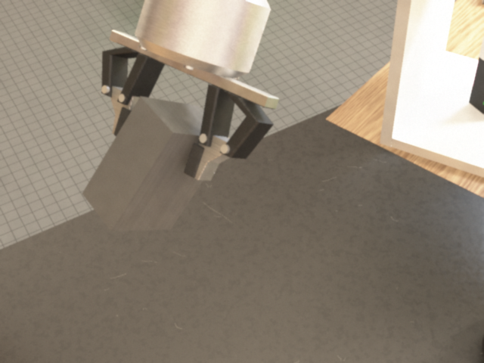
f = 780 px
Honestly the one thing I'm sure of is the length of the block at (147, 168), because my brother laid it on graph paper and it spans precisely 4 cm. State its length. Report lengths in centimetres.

4 centimeters

